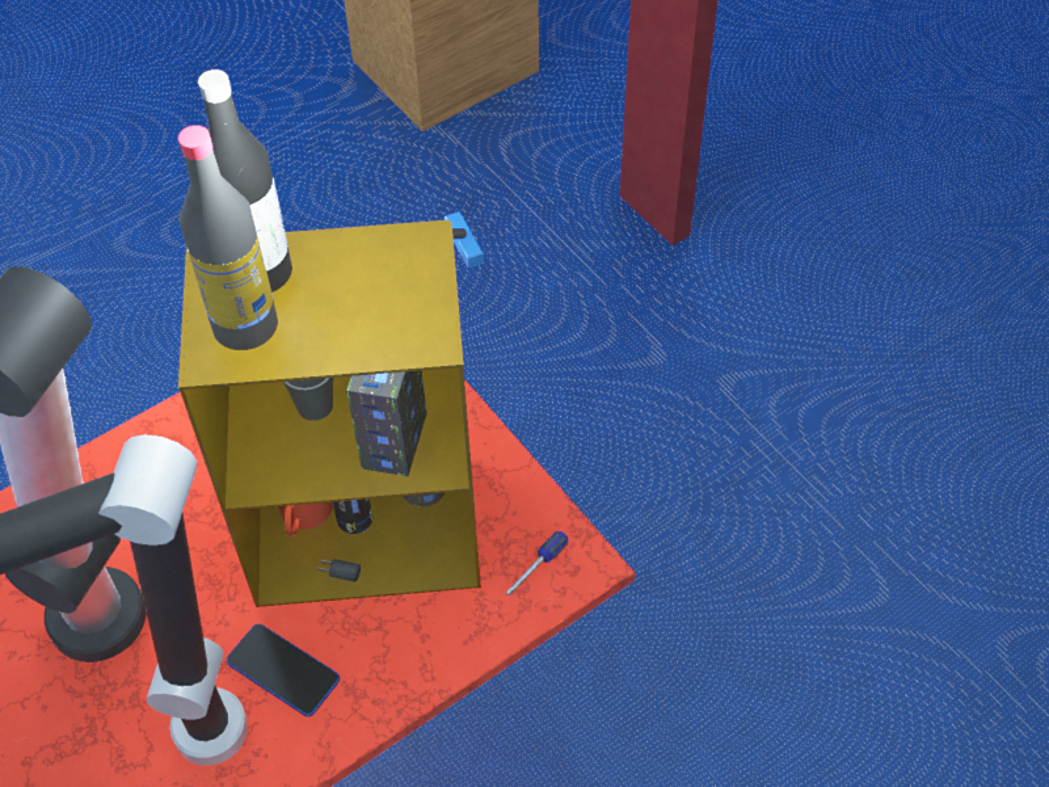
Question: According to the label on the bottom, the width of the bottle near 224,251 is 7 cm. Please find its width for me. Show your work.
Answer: Actual span ≈ 7.0 cm, as given
So the width is 7.0 cm.
